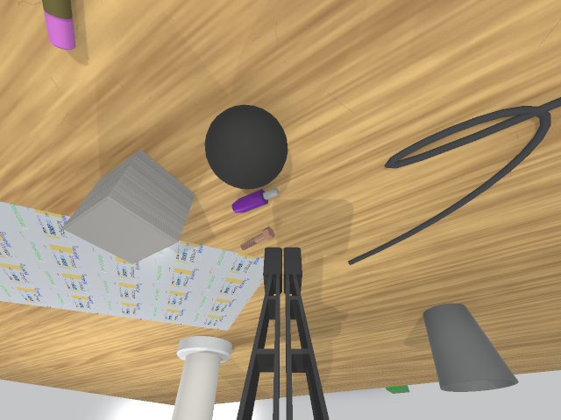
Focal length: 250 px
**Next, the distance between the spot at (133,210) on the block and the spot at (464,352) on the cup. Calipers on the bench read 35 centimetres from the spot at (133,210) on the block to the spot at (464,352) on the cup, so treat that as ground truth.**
35 centimetres.

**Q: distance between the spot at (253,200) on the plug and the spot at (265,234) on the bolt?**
Approximately 4.1 centimetres.

